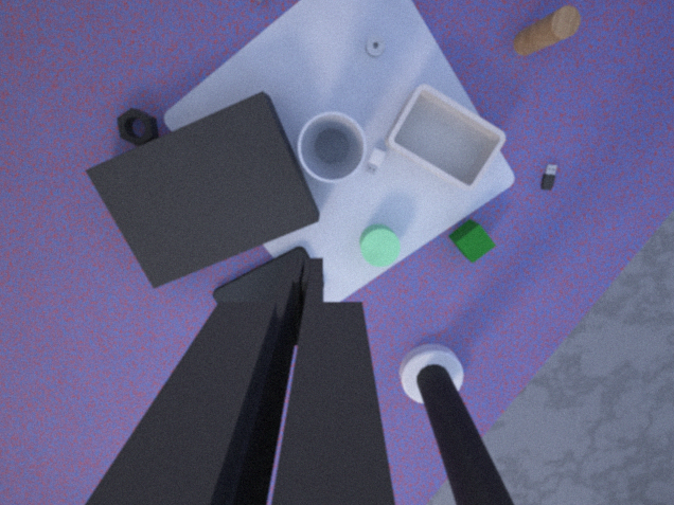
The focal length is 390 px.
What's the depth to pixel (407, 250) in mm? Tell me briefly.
The range from the camera to pixel (407, 250) is 535 millimeters.
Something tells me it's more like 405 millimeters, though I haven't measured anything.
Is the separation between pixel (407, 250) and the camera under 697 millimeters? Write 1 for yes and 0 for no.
1
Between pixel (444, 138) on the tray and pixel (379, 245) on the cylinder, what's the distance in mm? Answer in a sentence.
The vector from pixel (444, 138) on the tray to pixel (379, 245) on the cylinder has a length of 156 millimeters.
